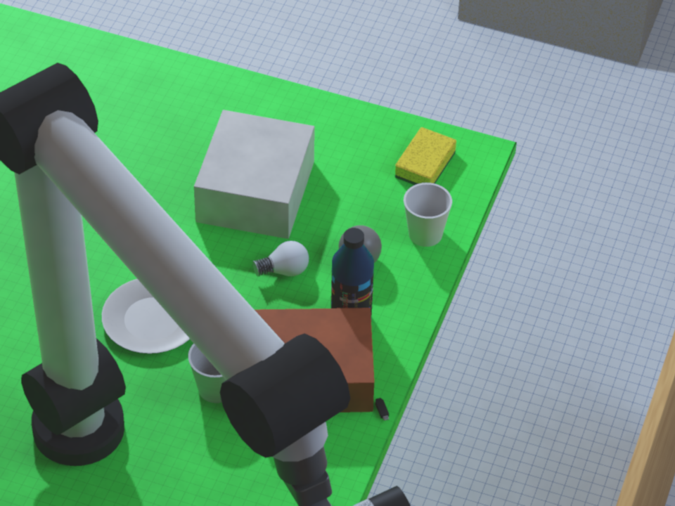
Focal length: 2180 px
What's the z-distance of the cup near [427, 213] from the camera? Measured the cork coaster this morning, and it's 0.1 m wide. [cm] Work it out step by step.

True size ≈ 6.5 cm
Edge pixels: (406, 214), (448, 214)
Size in the image = 448 - 406 = 42 px
Depth = focal length * true size / size in the image = 2180 * 6.5 / 42 = 337.4 cm
